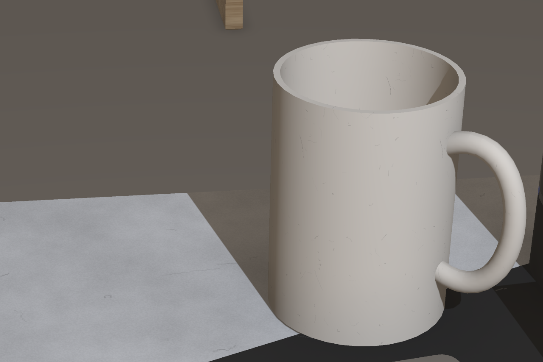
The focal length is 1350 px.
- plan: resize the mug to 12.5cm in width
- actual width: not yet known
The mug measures 11.2cm across.
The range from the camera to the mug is 56.8cm.
